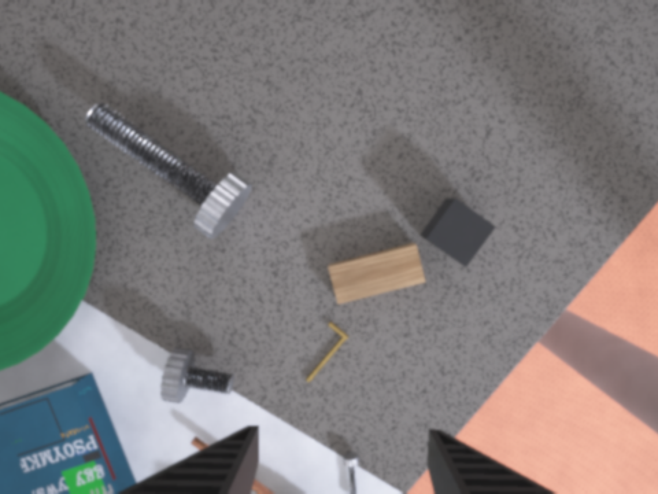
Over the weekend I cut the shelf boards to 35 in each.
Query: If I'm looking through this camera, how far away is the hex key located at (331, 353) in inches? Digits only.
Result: 15.2
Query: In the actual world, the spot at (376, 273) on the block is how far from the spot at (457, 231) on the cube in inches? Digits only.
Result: 2.6
